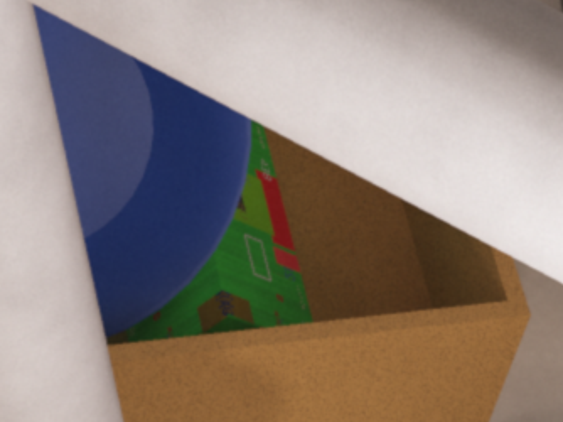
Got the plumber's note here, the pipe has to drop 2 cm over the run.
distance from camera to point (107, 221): 116 cm.
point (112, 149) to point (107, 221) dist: 4 cm.
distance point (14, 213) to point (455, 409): 54 cm.
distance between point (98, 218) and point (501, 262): 21 cm.
